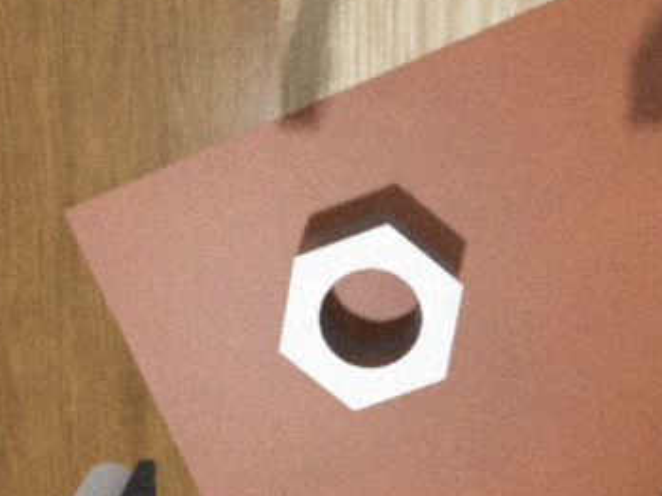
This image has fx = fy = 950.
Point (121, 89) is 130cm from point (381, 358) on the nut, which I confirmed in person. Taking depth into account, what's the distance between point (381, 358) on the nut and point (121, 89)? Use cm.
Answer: That's given as 130 cm.
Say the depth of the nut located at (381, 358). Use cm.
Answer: The depth is 29.5 cm.
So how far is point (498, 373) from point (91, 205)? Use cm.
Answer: It comes to 14.3 cm.
